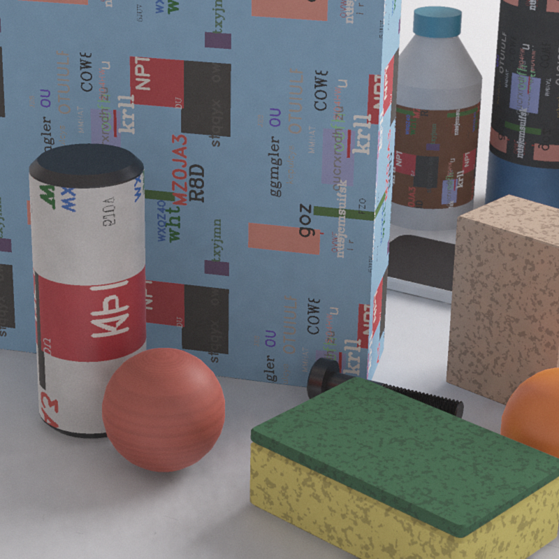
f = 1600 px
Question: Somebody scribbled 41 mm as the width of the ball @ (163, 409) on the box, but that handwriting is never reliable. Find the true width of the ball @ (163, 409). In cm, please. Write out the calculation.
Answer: Depth ≈ 72.3 cm
Edges: (102, 410), (224, 410)
Apparent size = 224 - 102 = 122 px
True size = depth · apparent size / focal length = 72.3 · 122 / 1600 = 5.5 cm
